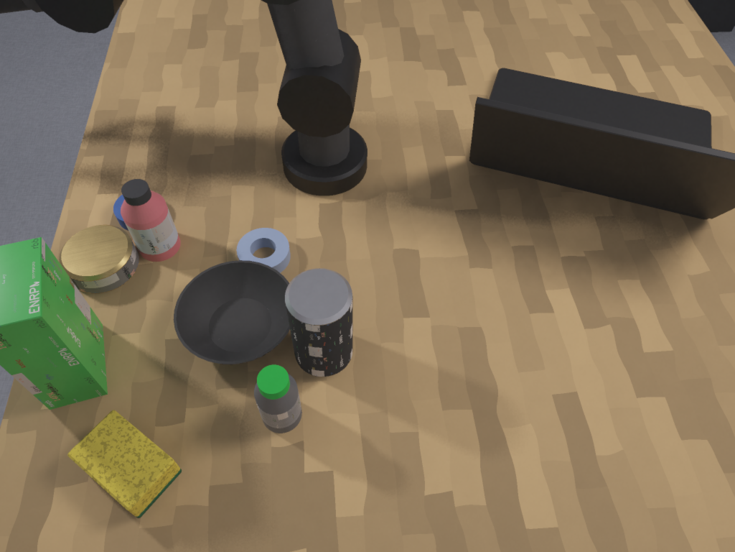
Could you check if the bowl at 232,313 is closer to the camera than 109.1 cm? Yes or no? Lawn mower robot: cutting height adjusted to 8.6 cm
Yes
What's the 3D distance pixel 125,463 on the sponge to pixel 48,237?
About 153.7 cm
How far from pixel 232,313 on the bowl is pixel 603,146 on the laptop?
About 46.4 cm
